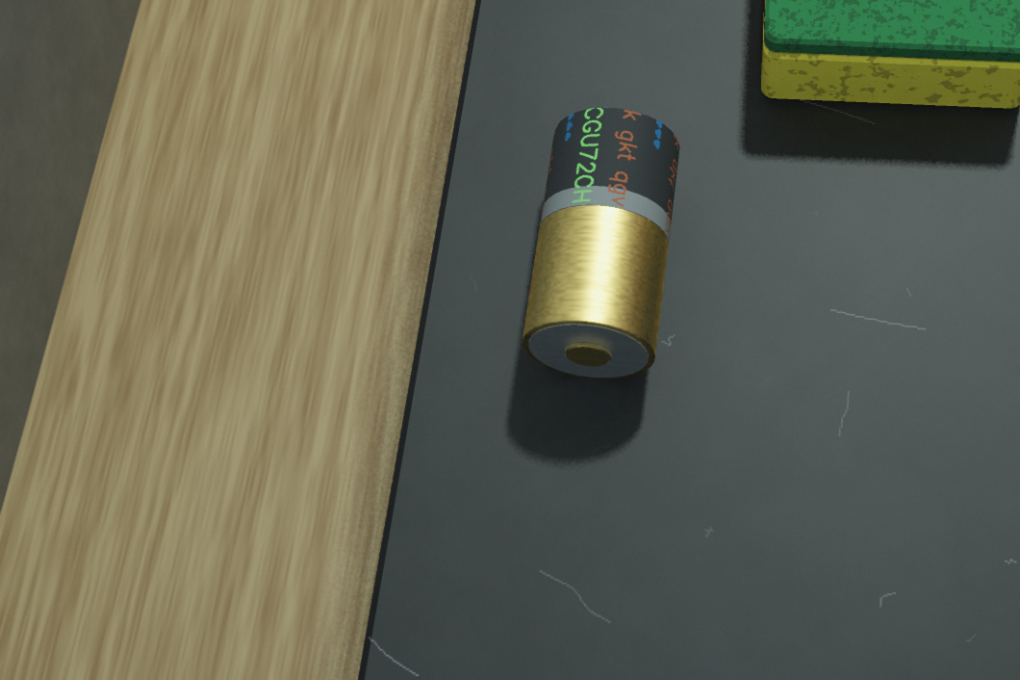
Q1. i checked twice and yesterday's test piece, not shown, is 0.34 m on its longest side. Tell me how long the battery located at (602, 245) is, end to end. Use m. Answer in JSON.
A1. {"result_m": 0.07}

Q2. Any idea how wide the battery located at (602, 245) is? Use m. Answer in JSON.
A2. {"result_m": 0.03}

